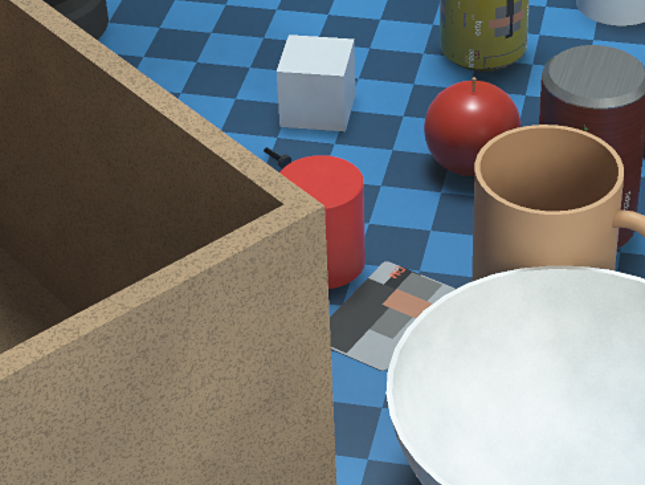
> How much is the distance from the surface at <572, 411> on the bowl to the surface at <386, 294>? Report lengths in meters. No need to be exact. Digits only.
0.15
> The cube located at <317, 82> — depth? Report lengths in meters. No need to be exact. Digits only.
1.16
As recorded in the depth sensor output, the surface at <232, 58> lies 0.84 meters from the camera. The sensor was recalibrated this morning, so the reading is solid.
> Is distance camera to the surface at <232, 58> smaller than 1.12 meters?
yes
